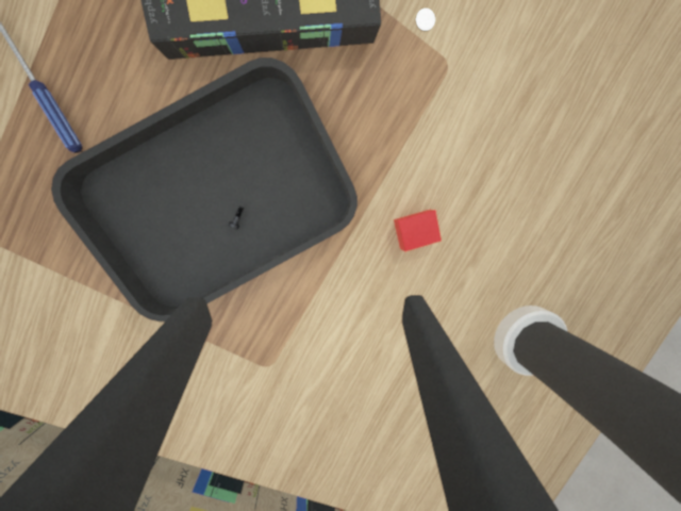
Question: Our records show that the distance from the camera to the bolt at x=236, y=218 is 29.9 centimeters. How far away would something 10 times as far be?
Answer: 299 centimeters

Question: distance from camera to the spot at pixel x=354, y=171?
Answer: 31.3 centimeters

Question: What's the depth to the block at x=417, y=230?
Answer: 31.4 centimeters

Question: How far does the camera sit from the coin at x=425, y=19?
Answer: 29.1 centimeters

